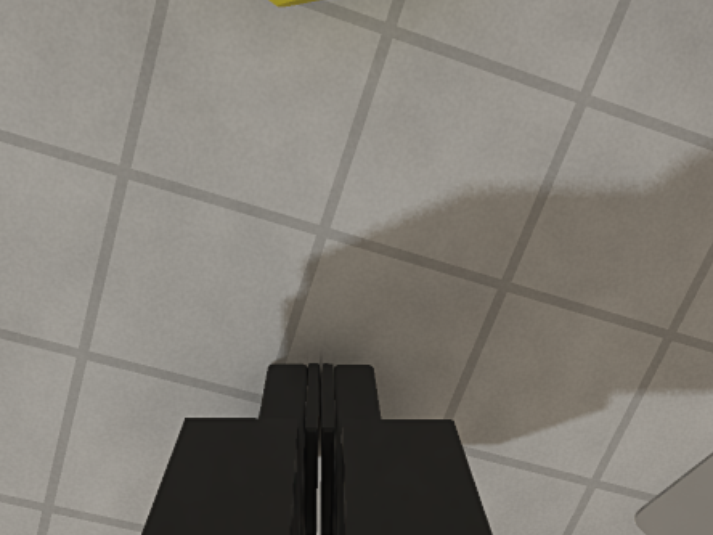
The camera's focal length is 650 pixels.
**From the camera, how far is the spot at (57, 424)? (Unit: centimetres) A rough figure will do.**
13 cm

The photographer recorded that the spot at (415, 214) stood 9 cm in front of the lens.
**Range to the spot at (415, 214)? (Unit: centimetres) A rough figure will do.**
9 cm

